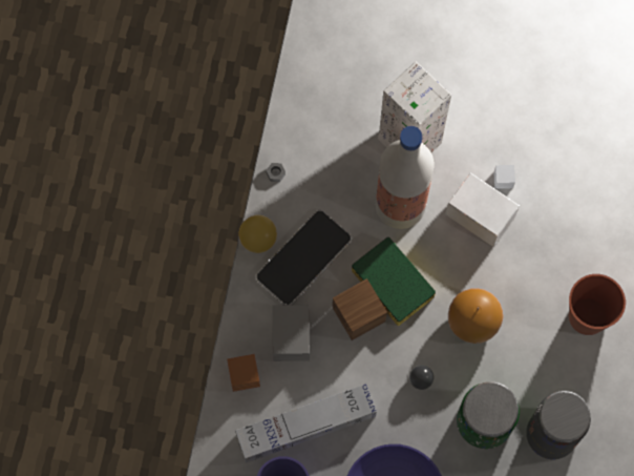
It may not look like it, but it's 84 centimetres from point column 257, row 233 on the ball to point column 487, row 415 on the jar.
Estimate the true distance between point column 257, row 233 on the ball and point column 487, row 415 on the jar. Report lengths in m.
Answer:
Straight line: 0.84 metres.
